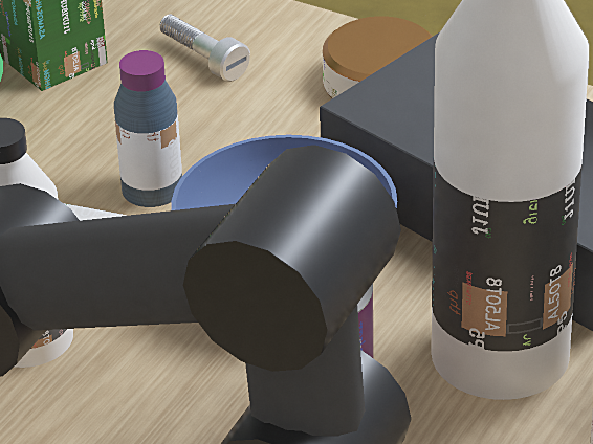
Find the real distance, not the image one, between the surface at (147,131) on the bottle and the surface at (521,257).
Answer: Approximately 314mm.
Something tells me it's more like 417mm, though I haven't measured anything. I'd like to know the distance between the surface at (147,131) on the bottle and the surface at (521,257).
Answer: Approximately 314mm.
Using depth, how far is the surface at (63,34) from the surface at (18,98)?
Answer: Approximately 59mm.
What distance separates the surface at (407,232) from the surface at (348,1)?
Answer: Approximately 1816mm.
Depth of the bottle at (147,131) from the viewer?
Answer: Approximately 1544mm.
